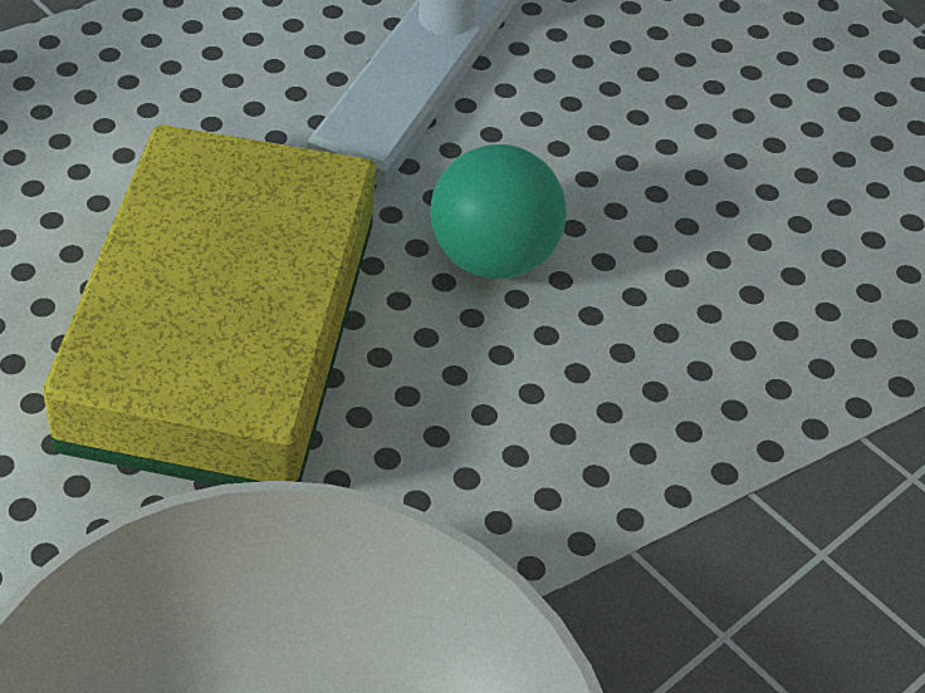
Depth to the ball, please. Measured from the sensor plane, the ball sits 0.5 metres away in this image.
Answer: 0.5 metres
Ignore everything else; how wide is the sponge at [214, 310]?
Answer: 0.077 metres
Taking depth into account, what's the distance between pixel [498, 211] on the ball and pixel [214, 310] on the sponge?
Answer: 0.092 metres
